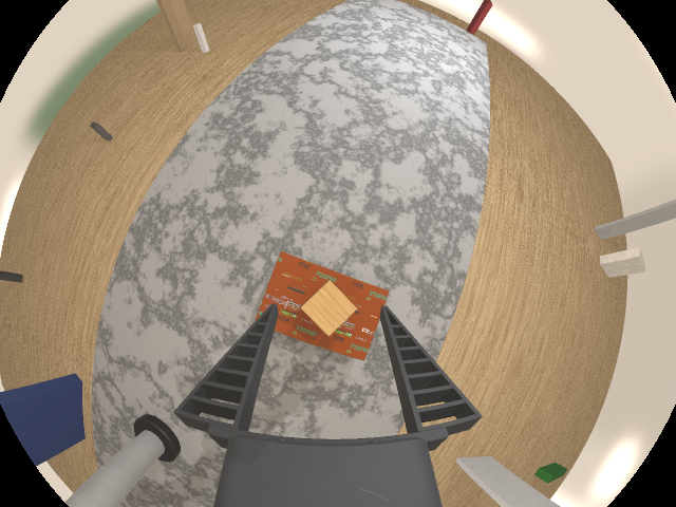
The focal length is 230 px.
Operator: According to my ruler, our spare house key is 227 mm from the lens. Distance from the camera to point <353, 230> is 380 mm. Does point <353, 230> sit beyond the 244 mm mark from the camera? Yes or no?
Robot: Yes
